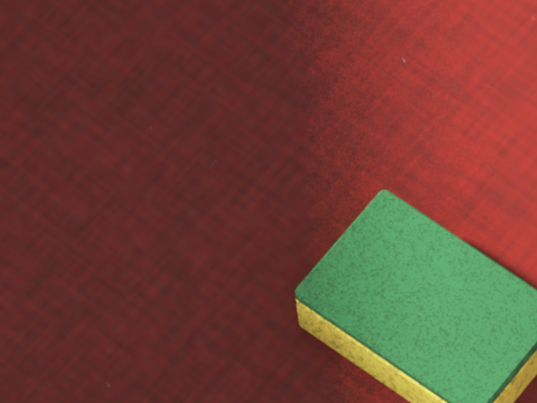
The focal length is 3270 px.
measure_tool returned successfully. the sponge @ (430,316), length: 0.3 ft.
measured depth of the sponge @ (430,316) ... 4.1 ft
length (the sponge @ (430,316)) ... 0.3 ft
